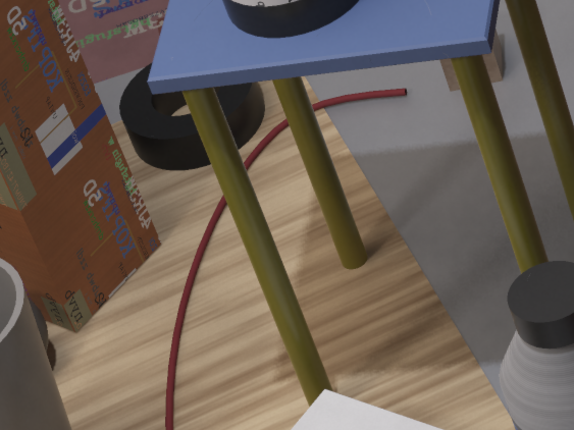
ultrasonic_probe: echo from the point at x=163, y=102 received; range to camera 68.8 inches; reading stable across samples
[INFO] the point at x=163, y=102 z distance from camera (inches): 68.8
